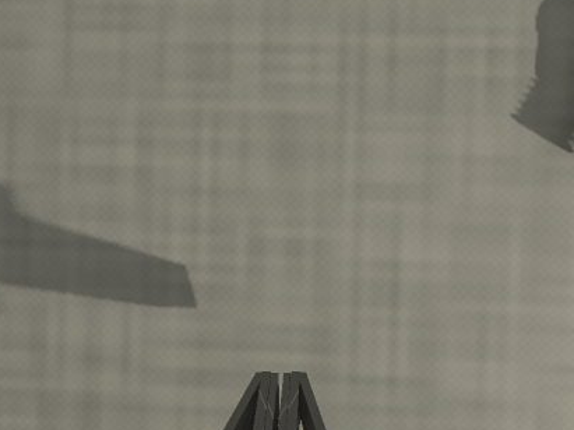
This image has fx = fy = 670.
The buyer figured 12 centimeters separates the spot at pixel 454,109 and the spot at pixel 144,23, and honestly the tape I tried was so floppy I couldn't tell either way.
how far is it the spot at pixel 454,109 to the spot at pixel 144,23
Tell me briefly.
It comes to 9.1 centimeters.
